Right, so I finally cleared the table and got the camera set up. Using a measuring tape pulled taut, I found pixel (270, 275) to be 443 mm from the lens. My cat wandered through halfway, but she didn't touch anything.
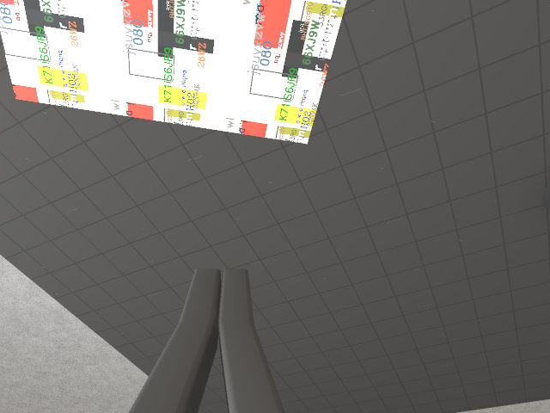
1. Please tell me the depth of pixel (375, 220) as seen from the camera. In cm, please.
39.2
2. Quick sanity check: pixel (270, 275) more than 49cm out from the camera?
No
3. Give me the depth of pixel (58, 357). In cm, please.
194.5
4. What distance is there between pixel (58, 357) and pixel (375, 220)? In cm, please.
211.4
